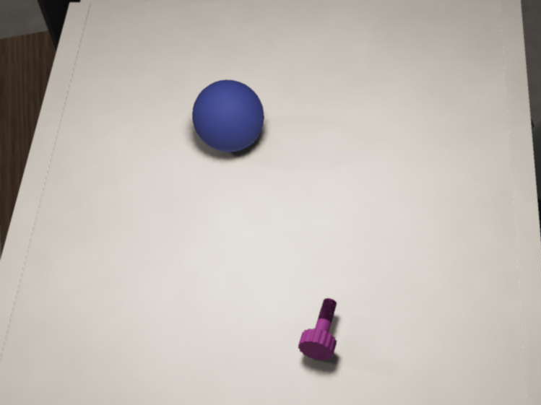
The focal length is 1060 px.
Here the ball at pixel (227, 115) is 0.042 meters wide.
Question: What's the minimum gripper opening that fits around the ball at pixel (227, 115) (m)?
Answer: 0.042 meters.

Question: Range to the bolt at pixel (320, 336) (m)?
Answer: 0.552 meters.

